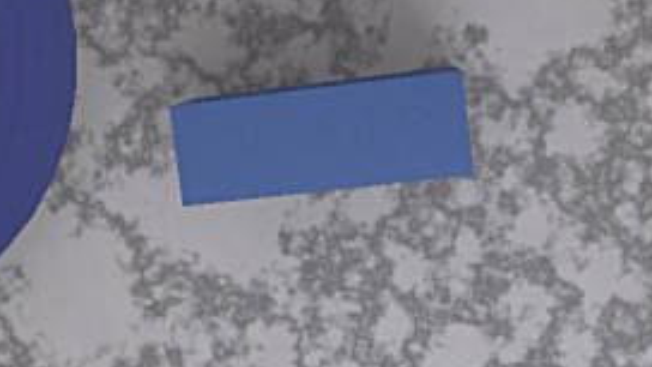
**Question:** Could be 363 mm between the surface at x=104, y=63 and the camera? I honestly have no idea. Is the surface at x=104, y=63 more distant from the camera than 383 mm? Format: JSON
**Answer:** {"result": true}

